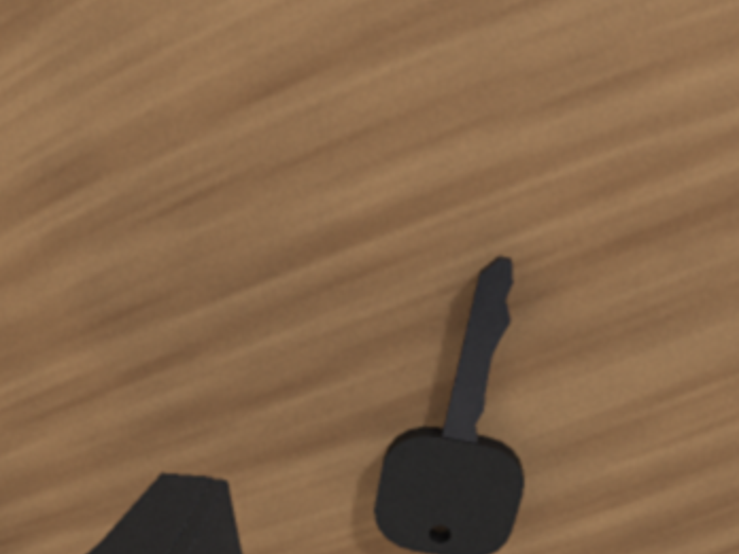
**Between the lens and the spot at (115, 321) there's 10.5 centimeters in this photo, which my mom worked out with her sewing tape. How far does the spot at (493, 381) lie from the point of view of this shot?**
10 centimeters.

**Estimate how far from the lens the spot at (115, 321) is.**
10.5 centimeters.

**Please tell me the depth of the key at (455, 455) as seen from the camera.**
10.1 centimeters.

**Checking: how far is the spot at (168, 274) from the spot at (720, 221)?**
7.1 centimeters.

